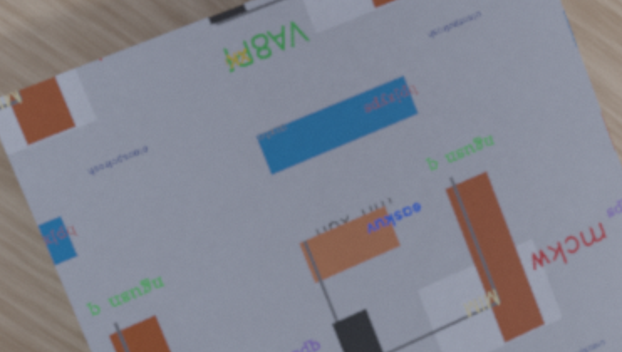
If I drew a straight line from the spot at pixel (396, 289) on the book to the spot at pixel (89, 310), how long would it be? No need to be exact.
0.07 m

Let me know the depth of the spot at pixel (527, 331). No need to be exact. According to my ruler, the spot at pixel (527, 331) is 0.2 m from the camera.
0.2 m

